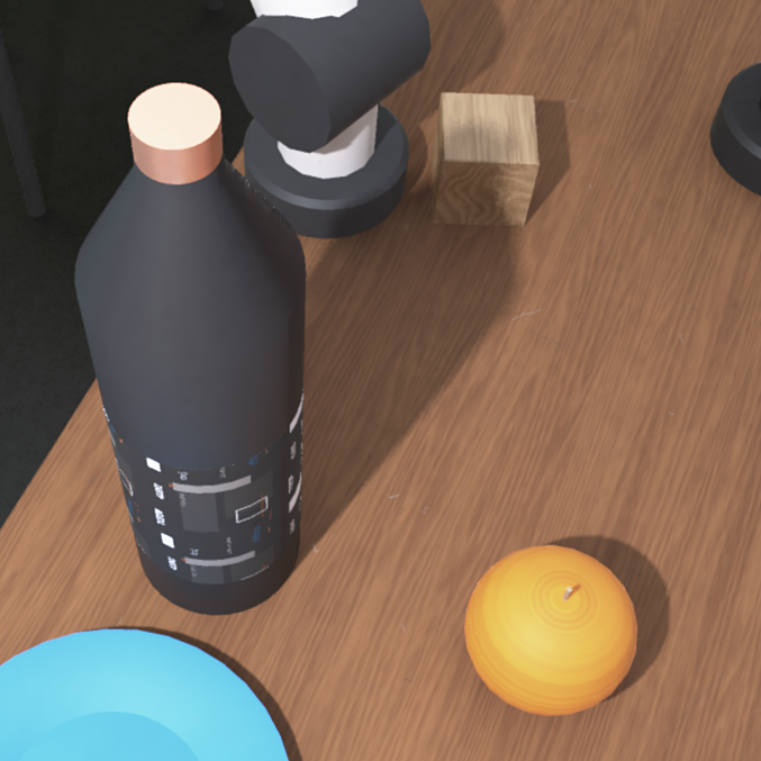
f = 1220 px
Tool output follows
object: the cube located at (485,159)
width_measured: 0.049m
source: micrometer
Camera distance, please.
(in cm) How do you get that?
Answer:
Physical span = 4.9 cm (from the question)
Edge pixels: (432, 157), (538, 161)
Apparent span = √((538 - 432)² + (161 - 157)²) = 106 px
Distance from the camera = focal length · physical span / apparent span = 1220 · 4.9 / 106 = 56.4 cm
